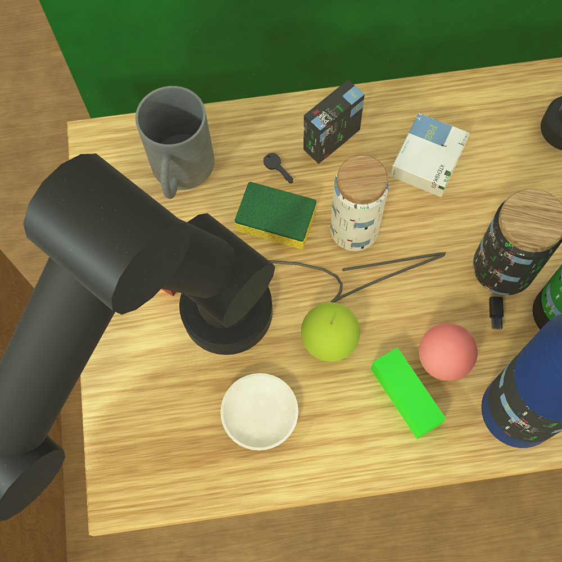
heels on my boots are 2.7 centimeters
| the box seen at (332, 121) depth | 100.3 centimeters. |
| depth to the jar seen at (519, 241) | 87.1 centimeters. |
